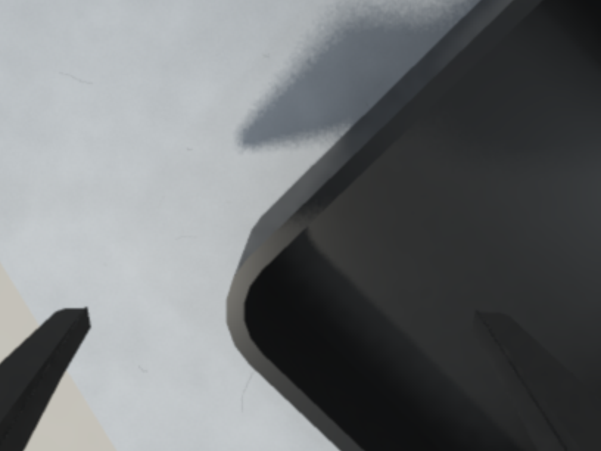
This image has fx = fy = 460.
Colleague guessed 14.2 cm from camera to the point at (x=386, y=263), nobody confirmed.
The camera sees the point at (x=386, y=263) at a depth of 18.7 cm.
